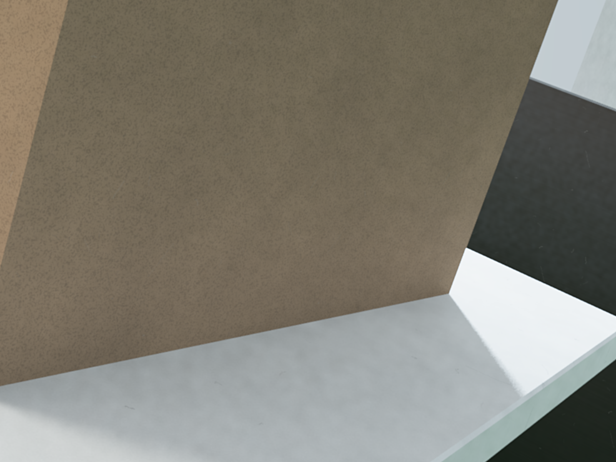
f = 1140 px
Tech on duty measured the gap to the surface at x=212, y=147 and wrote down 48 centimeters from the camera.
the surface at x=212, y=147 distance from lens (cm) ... 48
